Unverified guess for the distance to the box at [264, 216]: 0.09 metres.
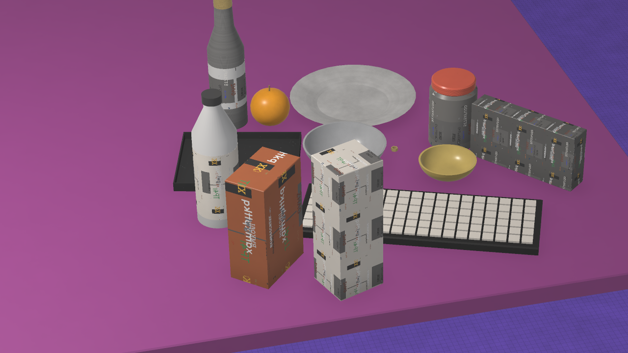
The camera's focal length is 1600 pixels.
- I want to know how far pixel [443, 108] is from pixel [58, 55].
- About 0.76 metres
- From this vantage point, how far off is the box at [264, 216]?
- About 2.2 metres
